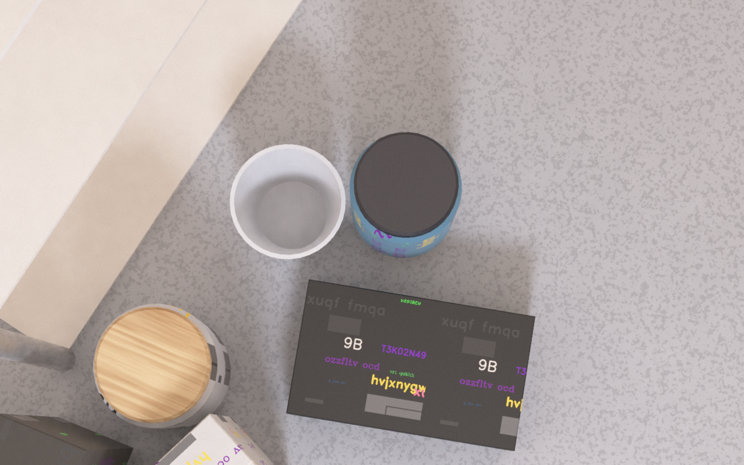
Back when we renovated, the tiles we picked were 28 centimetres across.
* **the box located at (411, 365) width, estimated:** 10 centimetres
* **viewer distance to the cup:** 132 centimetres
